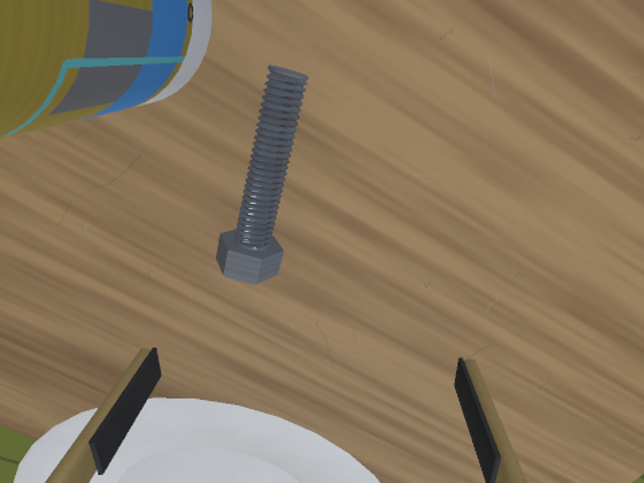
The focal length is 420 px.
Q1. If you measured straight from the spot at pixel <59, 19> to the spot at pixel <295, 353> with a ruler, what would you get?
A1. Roughly 13.4 centimetres.

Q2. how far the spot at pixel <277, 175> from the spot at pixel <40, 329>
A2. Roughly 12.4 centimetres.

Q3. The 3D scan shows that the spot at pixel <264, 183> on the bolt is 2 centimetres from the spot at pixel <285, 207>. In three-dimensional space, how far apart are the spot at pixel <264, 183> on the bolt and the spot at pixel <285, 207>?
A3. 2 centimetres.

